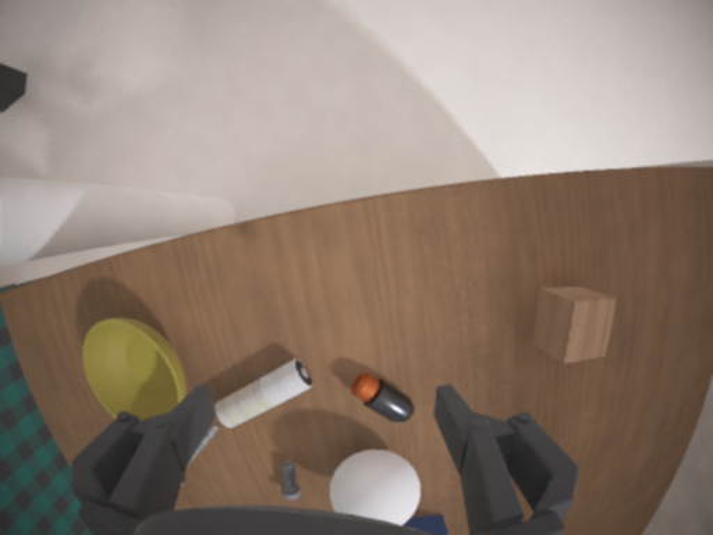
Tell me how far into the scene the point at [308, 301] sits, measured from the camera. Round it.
20 centimeters.

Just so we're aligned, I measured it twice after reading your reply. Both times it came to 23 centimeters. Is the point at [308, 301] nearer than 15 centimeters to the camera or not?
No.

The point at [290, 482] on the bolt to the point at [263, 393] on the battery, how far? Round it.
10 centimeters.

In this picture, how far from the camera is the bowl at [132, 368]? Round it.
23 centimeters.

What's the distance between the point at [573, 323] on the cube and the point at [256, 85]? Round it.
110 centimeters.

